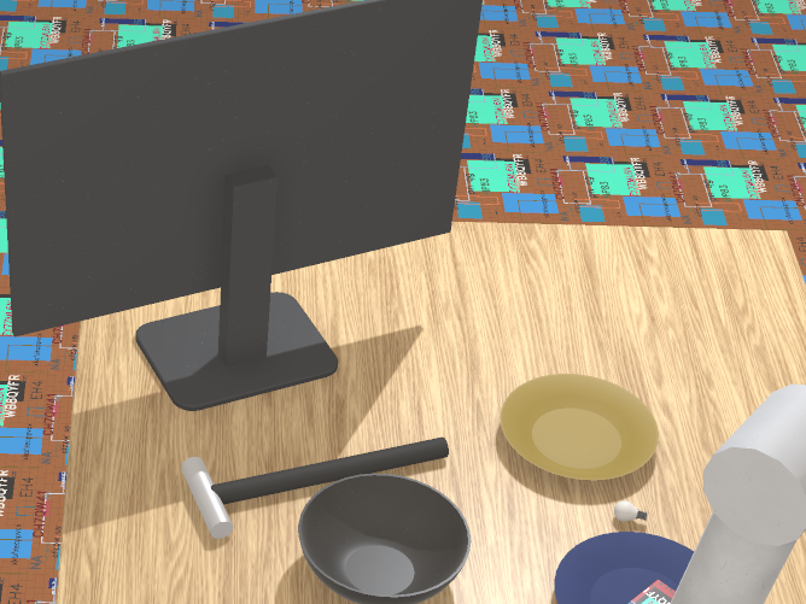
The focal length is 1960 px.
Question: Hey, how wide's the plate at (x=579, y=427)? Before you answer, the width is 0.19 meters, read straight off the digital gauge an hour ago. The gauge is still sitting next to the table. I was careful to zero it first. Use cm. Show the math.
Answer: Real size ≈ 19.0 cm (given)
So the width is 19.0 cm.
